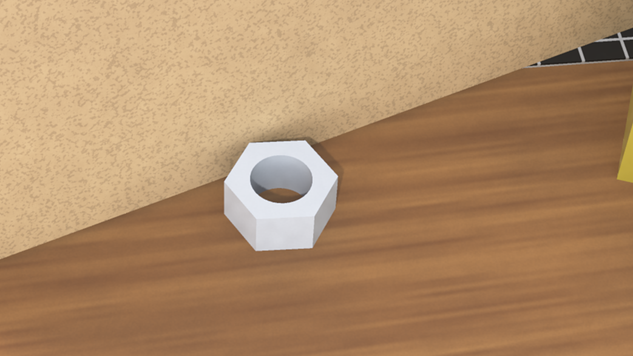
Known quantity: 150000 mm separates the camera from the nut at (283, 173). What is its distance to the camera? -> It looks closer to 538 mm, so I'd double-check that 150000 mm.
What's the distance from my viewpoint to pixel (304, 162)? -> 529 mm
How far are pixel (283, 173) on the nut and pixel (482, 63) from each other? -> 85 mm
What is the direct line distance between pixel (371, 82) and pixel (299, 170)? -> 40 mm
